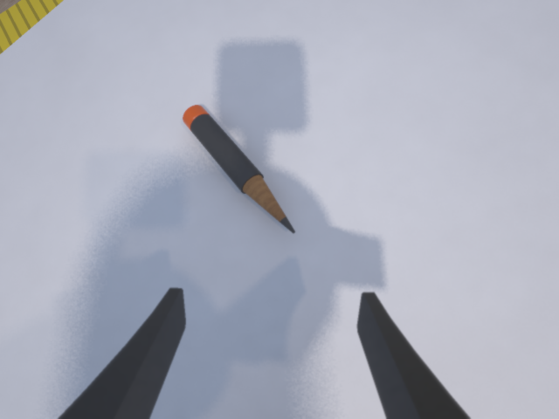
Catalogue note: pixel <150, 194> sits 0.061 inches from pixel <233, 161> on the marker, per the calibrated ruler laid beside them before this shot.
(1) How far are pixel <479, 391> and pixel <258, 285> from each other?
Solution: 4.1 inches.
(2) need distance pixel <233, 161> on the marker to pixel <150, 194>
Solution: Roughly 2.3 inches. The 0.061 inches figure must have the wrong number or unit.
